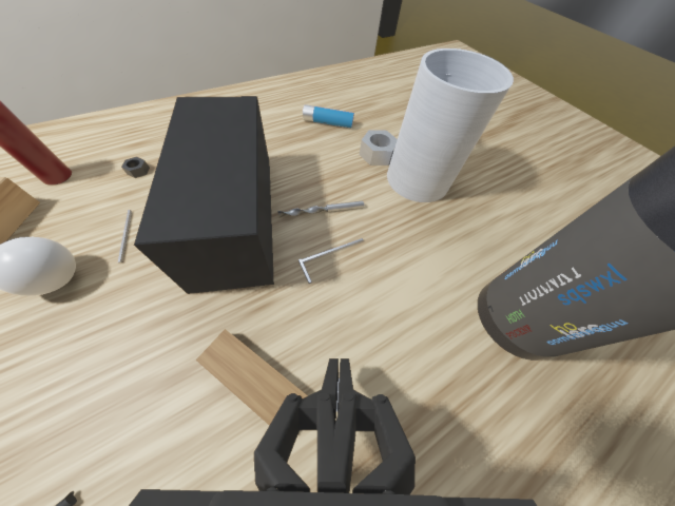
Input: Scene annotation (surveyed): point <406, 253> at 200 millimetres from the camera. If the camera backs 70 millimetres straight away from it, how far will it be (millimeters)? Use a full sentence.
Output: It works out to 270 millimetres.
